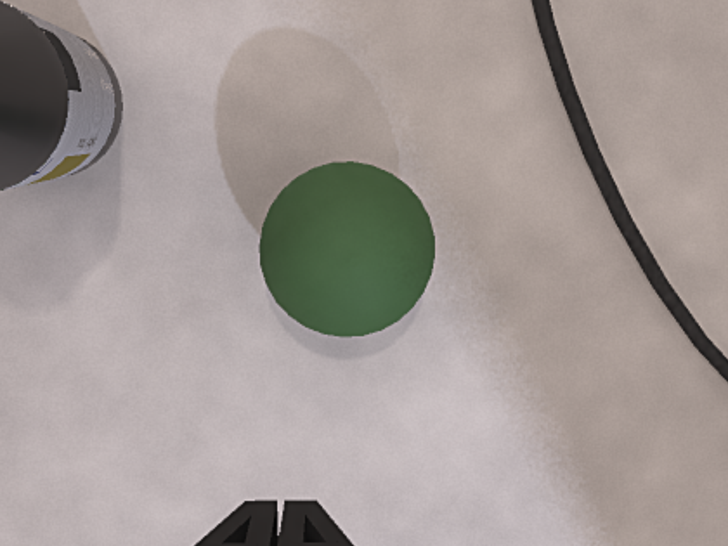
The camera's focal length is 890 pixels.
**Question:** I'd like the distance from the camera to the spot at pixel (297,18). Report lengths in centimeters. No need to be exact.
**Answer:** ~30 centimetres.

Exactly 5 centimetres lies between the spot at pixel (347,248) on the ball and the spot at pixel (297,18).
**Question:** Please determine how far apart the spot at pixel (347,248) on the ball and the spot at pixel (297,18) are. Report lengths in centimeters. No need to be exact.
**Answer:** 5 centimetres.

